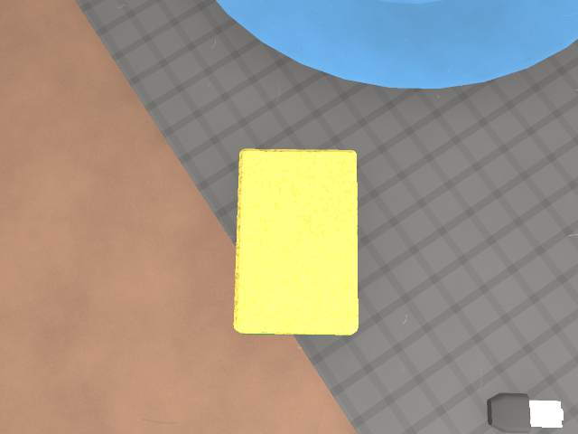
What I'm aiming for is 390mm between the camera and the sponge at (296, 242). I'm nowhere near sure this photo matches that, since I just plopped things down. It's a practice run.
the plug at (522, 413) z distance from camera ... 308mm.
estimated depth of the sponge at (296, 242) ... 313mm.
